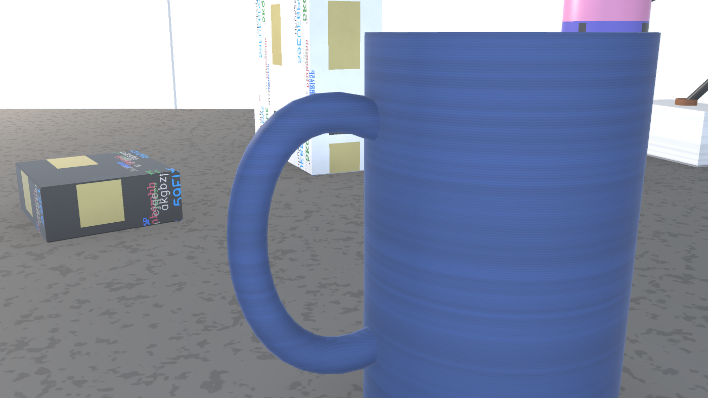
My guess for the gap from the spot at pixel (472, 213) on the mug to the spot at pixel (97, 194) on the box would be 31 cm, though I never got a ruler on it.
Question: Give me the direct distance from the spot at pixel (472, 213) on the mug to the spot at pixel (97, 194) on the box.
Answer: My estimate is 26.8 cm.

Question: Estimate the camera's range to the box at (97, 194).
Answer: The box at (97, 194) sits about 35.3 cm away.

